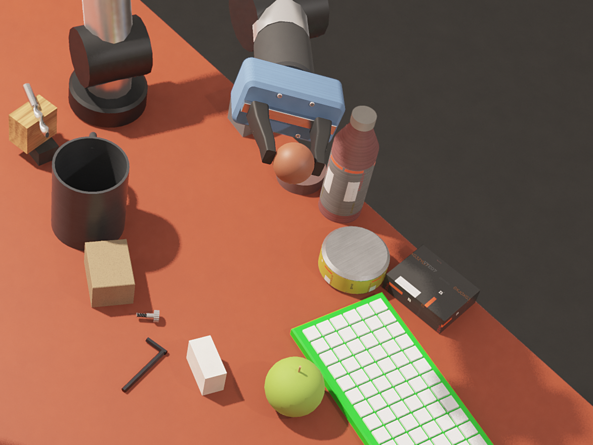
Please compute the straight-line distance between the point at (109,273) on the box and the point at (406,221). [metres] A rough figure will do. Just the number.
1.5
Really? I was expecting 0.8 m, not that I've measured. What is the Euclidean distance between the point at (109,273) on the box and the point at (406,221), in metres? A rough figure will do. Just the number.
1.5
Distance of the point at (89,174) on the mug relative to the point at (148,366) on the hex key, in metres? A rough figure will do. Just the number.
0.3
